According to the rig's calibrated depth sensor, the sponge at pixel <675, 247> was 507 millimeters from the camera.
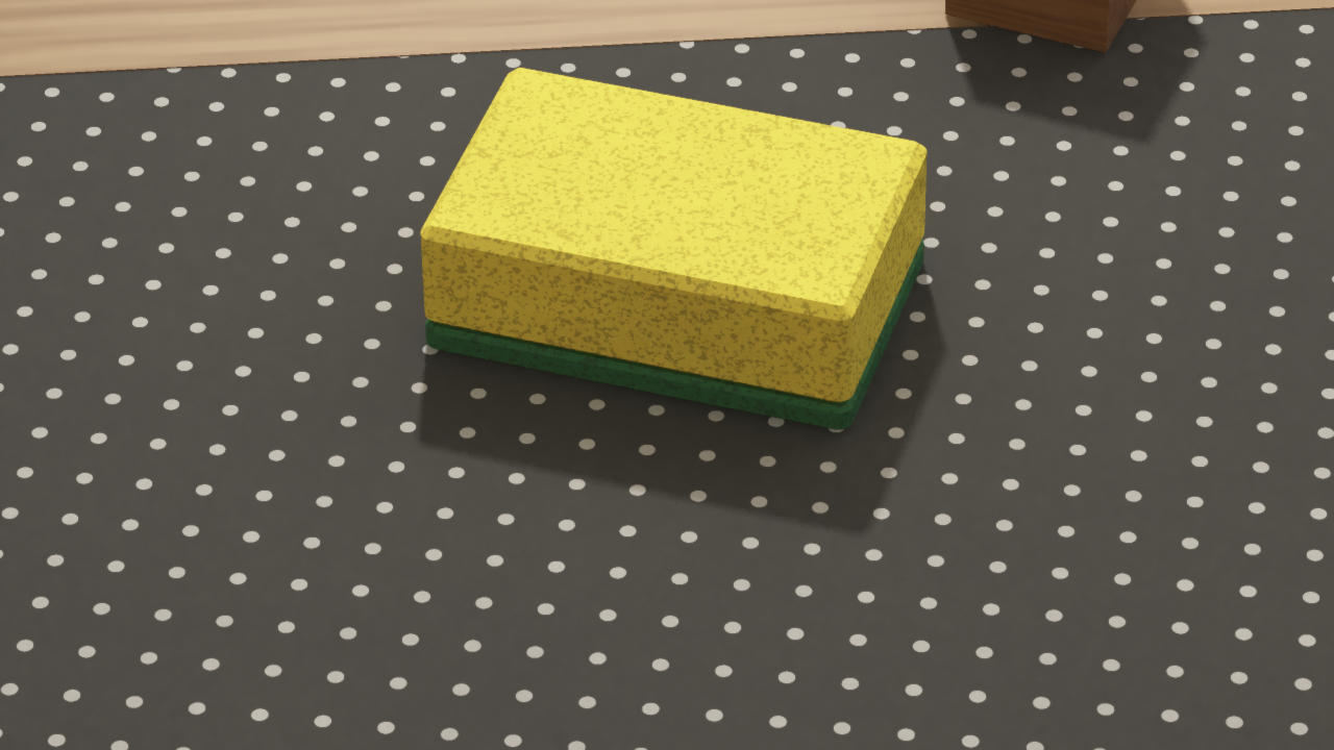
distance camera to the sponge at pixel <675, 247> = 507 millimeters
